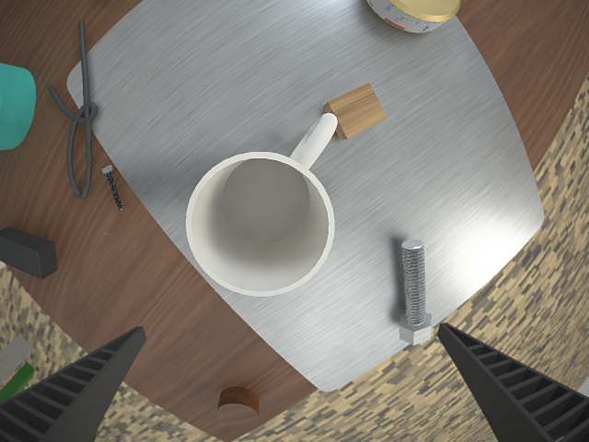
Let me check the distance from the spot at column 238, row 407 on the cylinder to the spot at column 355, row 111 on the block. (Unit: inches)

11.8 inches.

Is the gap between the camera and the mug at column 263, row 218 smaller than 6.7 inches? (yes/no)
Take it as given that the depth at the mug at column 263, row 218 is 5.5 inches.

Yes.

